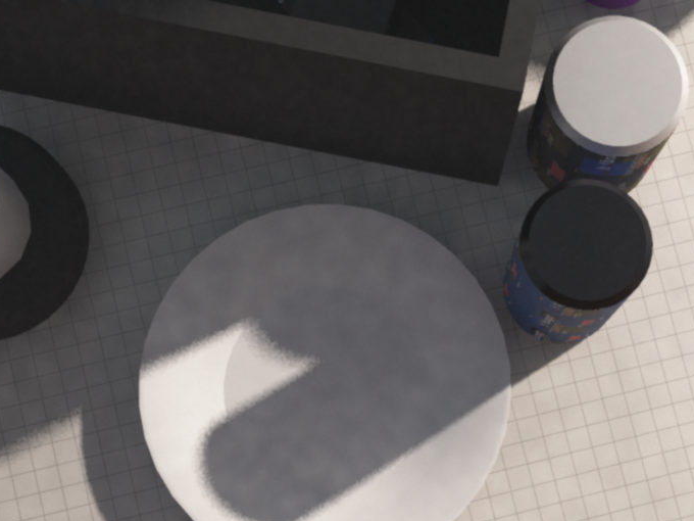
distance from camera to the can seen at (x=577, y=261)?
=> 683 mm
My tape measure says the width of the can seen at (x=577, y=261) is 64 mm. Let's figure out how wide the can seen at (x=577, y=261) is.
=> 64 mm
